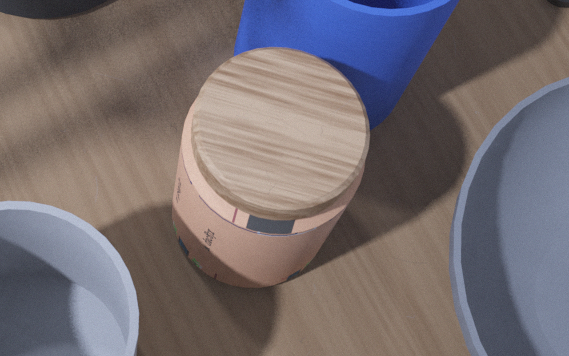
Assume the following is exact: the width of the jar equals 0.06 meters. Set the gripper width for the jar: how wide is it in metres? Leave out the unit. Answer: 0.06
